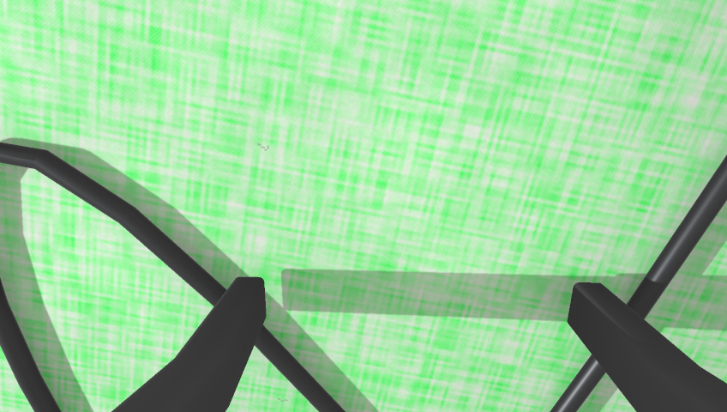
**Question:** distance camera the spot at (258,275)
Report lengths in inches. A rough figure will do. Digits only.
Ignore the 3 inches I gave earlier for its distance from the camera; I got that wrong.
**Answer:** 4

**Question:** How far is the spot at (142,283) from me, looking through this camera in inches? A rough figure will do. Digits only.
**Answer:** 4

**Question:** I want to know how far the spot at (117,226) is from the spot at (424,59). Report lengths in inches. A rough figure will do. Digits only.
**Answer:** 3

